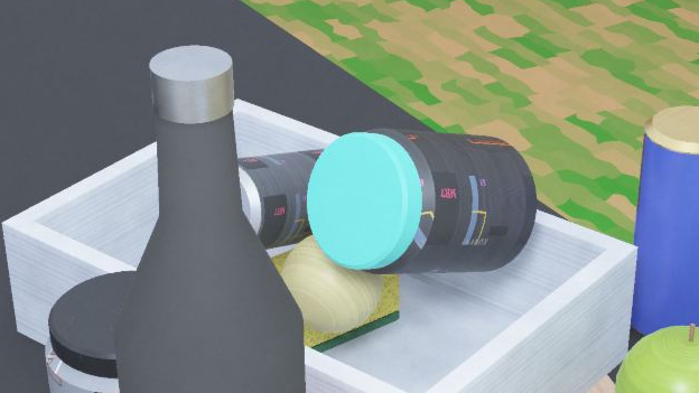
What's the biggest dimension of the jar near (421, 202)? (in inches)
5.1 inches

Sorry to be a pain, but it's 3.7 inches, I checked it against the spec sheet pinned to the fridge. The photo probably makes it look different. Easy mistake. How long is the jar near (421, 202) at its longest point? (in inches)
3.7 inches

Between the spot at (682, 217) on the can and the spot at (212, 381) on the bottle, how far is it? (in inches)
11 inches

